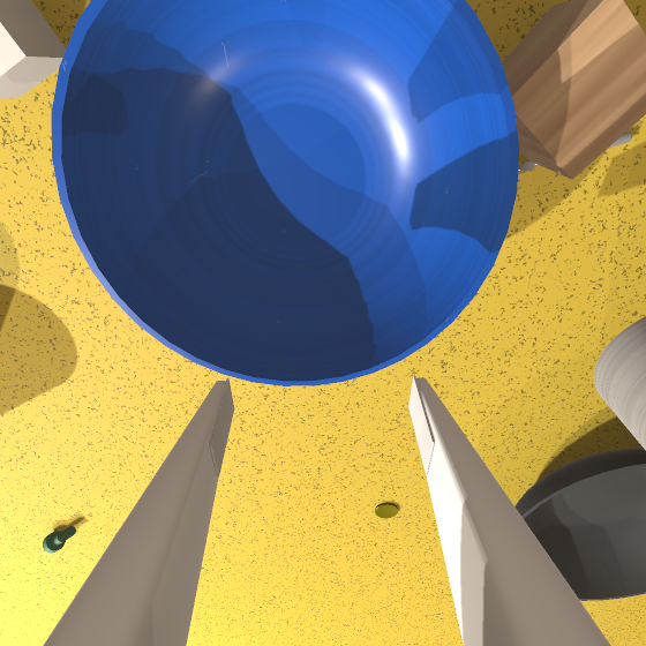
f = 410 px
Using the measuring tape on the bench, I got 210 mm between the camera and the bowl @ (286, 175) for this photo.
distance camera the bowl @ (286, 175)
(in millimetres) 210 mm.
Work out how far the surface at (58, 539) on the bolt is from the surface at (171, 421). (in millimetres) 191 mm
